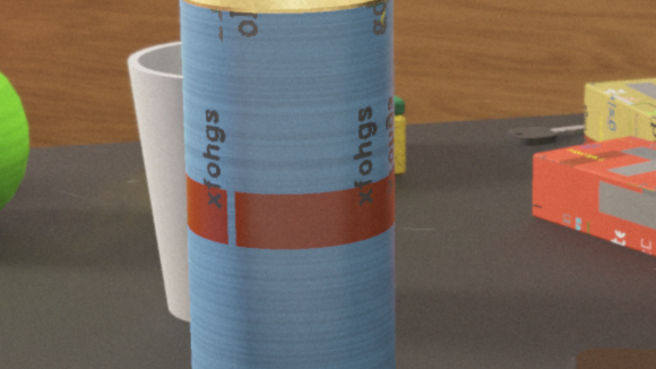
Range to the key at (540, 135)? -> 92.8 centimetres.
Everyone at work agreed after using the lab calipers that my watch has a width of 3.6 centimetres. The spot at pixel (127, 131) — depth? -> Its depth is about 472.9 centimetres.
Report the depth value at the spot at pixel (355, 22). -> 52 centimetres.
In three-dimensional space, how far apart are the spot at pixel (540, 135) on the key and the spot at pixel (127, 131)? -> It's about 383.9 centimetres.
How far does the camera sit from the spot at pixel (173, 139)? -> It's about 67.5 centimetres away.
